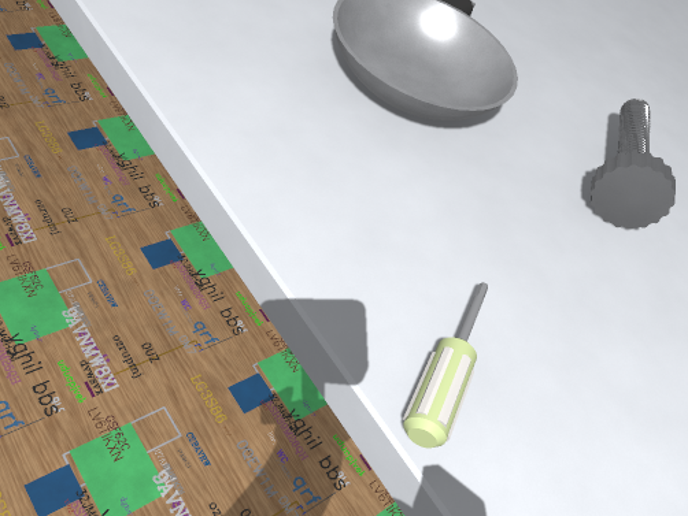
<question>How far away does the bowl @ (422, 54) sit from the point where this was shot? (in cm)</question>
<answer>45.5</answer>
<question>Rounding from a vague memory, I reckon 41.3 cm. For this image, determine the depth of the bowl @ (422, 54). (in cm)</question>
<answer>45.5</answer>
